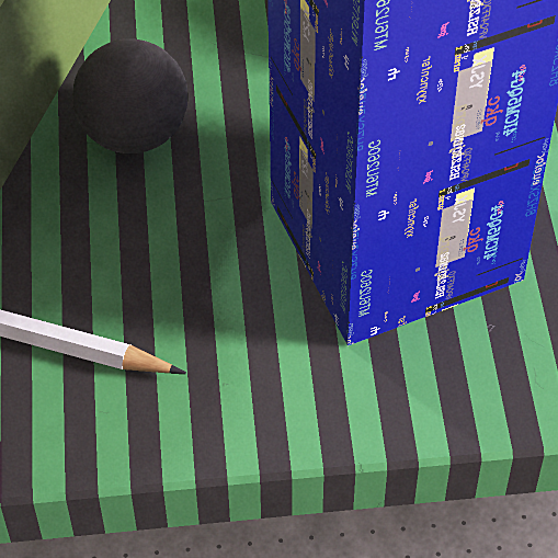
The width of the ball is 4.1 centimetres.
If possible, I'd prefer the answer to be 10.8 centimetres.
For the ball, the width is 4.1 centimetres.
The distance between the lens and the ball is 60.5 centimetres.
